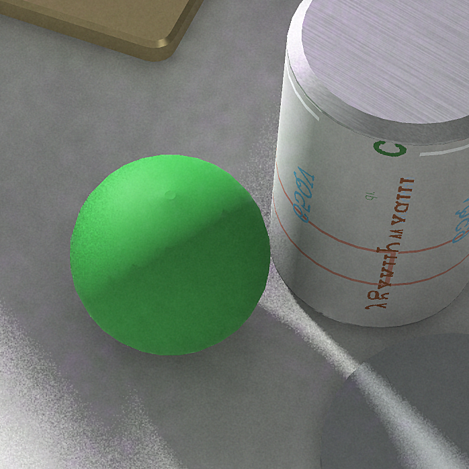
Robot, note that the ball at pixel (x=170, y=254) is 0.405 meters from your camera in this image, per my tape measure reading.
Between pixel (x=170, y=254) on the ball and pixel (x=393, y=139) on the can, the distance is 0.069 meters.
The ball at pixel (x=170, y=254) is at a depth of 0.405 meters.
